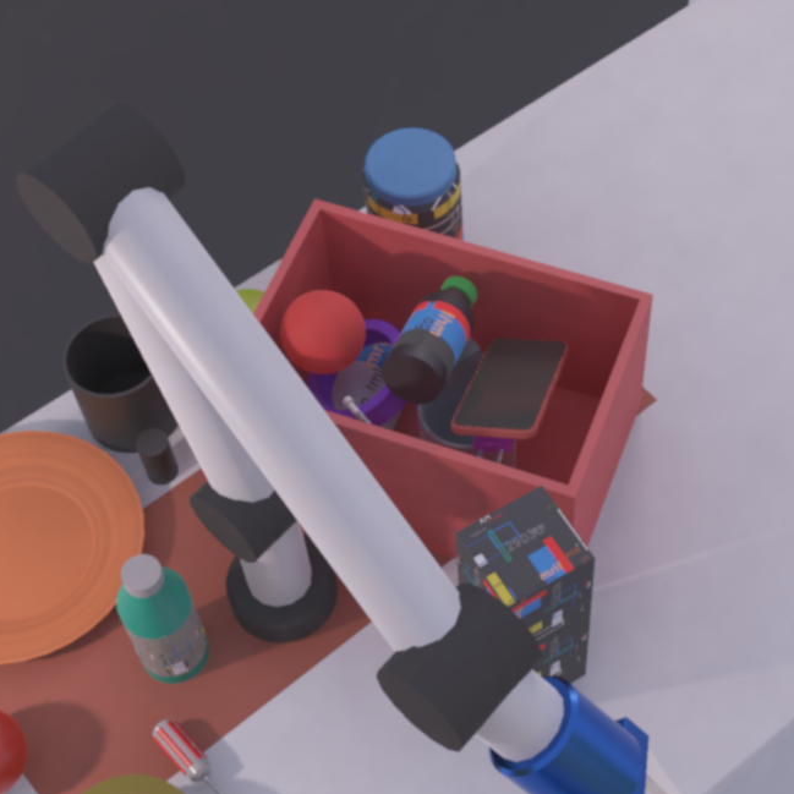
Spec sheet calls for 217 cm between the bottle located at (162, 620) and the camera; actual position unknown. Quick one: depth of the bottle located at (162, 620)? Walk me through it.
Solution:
Actual span ≈ 5.2 cm
Edges: (129, 633), (192, 603)
Span in pixels = √((192 - 129)² + (633 - 603)²) = 70 px
Focal length ≈ 1660 px
Distance from the camera = focal length × actual span / span in pixels = 1660 × 5.2 / 70 = 123.3 cm
